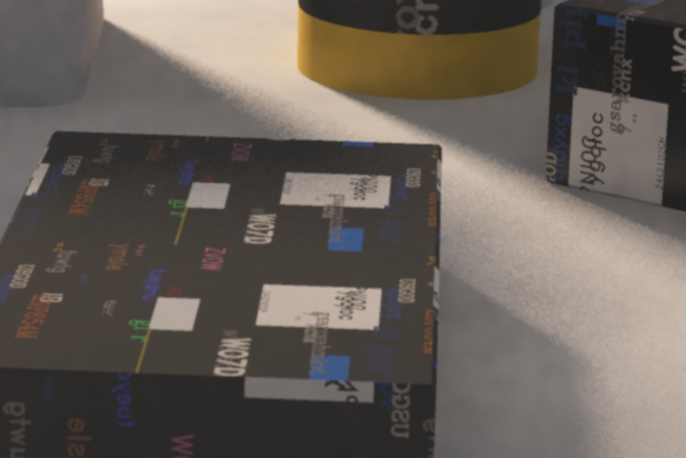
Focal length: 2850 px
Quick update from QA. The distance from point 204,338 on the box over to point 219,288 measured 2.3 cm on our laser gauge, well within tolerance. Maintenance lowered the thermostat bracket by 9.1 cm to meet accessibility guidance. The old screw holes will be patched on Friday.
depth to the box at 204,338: 43.1 cm
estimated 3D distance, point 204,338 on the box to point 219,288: 2.3 cm
